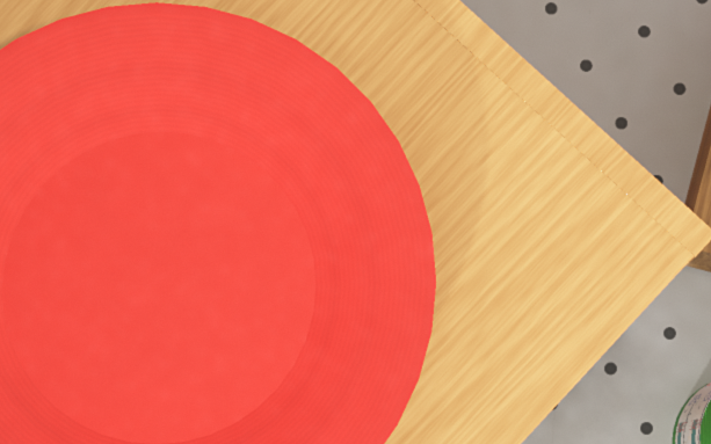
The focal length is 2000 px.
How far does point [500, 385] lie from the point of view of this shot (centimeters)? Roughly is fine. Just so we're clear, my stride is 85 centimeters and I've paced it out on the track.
60 centimeters
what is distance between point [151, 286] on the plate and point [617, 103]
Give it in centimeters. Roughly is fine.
39 centimeters
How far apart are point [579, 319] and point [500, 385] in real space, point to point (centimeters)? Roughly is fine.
3 centimeters
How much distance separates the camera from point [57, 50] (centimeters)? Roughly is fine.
61 centimeters
